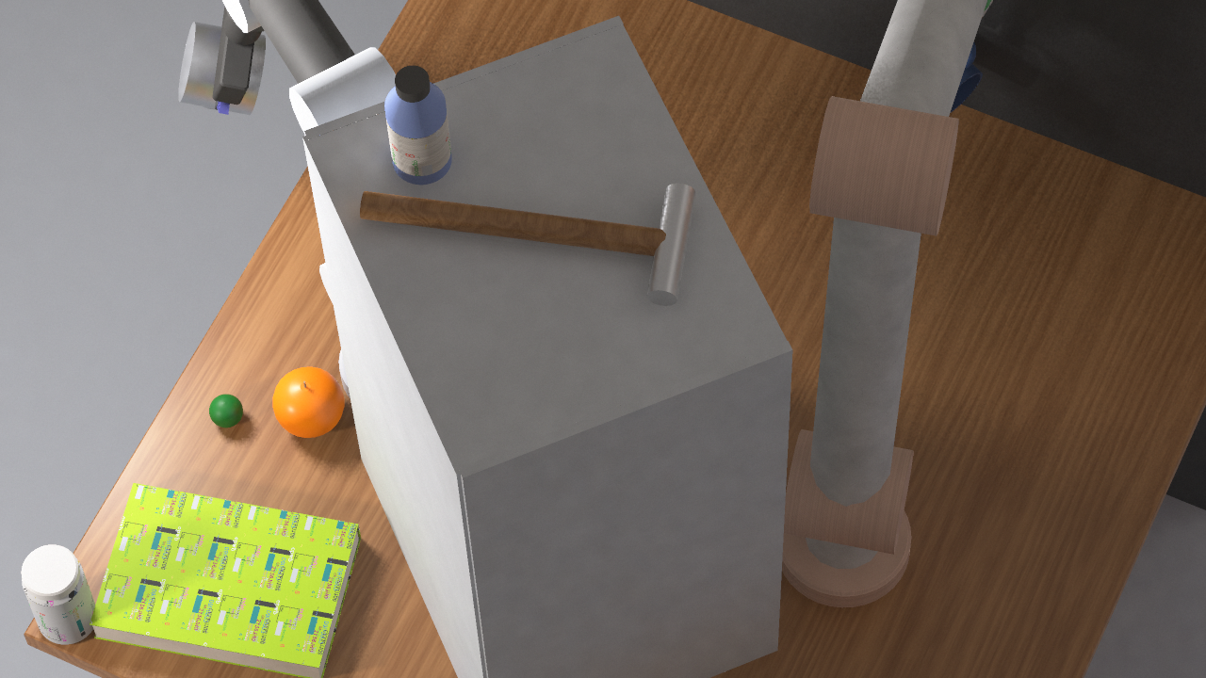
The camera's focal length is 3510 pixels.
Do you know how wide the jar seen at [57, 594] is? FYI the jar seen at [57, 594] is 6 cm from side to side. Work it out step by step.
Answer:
True size ≈ 6.0 cm (from the question)
So the width is 6.0 cm.
